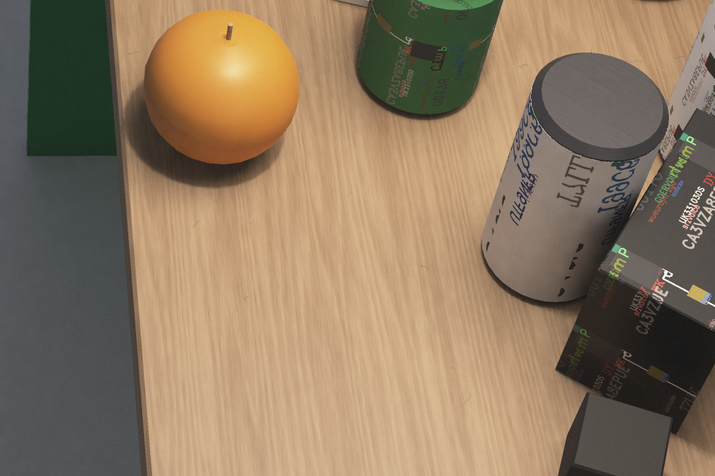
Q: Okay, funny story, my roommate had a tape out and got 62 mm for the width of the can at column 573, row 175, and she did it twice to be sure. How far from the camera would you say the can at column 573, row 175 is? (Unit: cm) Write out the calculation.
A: Actual size = 6.2 cm (from the question)
Opposite edges: (508, 156), (636, 199)
Apparent size = sqrt((636 - 508)**2 + (199 - 156)**2) = 135 px
Focal length ~ 1940 px
Depth = focal length * actual size / apparent size = 1940 * 6.2 / 135 = 89.1 cm
